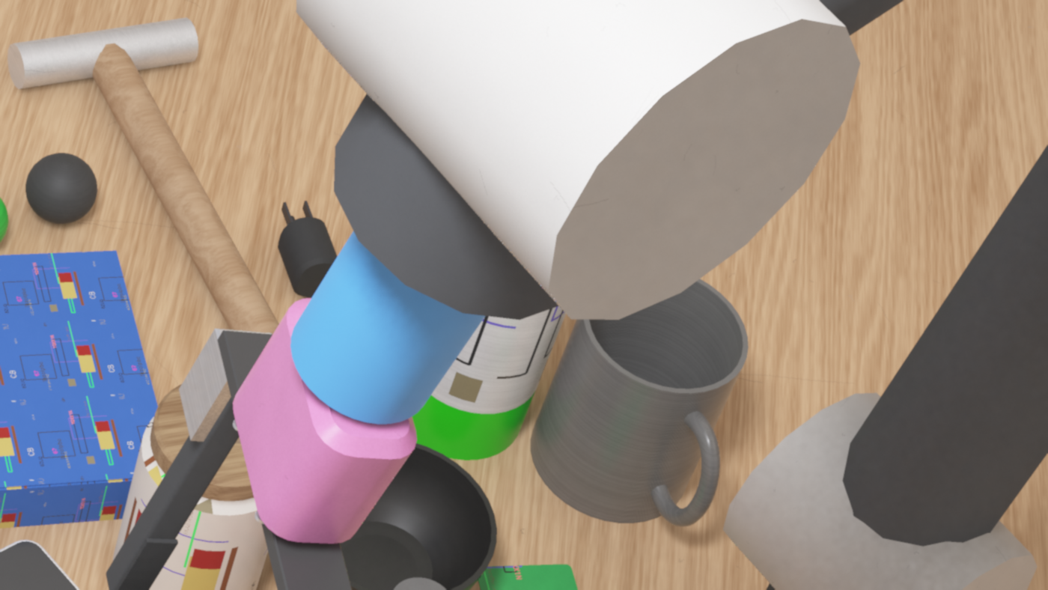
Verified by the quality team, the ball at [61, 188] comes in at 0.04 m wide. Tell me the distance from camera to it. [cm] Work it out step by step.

Physical size = 4.0 cm (from the question)
Edges: (25, 188), (96, 188)
Size in the image = 96 - 25 = 71 px
Focal length ≈ 2860 px
Distance from the camera = focal length × physical size / size in the image = 2860 × 4.0 / 71 = 161.1 cm
